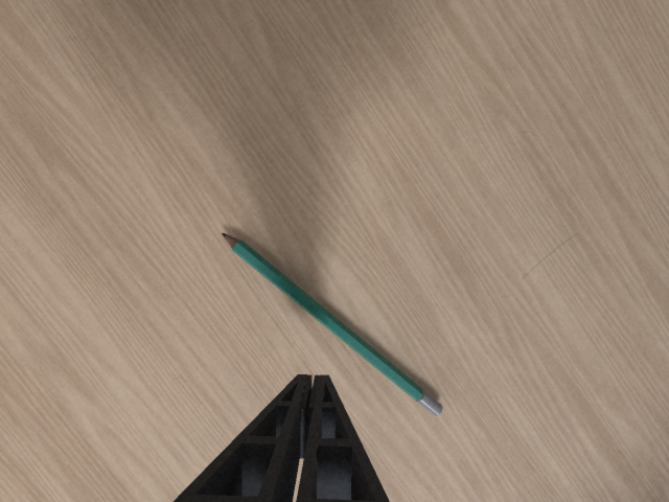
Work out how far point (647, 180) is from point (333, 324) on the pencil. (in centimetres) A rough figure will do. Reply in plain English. From point (333, 324) on the pencil to point (647, 180) it is 19 cm.
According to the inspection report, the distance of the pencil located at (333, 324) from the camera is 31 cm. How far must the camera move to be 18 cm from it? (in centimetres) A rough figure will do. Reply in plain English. That comes to 13 cm.
